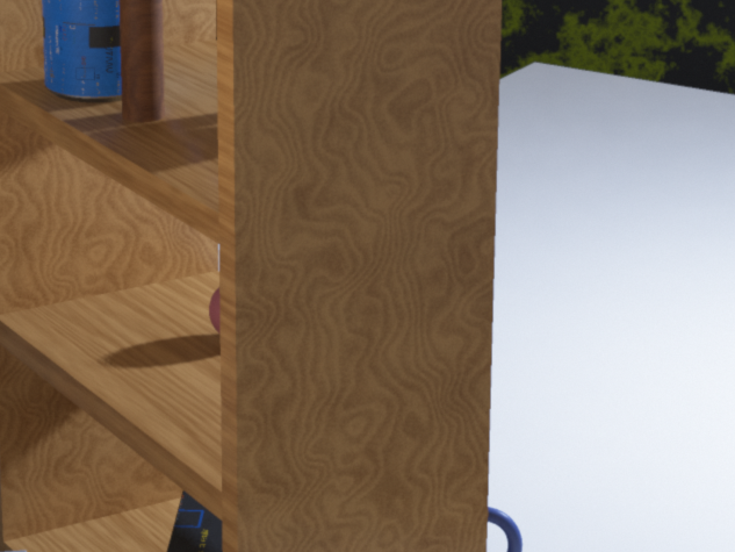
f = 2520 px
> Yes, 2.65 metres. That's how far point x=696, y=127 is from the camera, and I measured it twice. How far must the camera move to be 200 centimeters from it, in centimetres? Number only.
65
